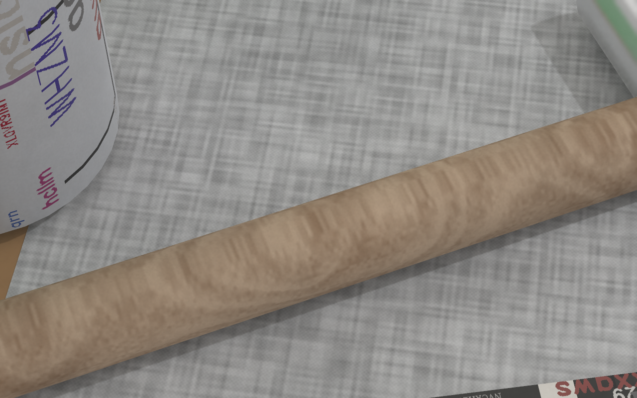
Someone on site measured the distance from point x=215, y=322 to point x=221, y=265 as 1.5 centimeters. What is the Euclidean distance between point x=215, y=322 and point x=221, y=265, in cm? 1.5 centimeters.
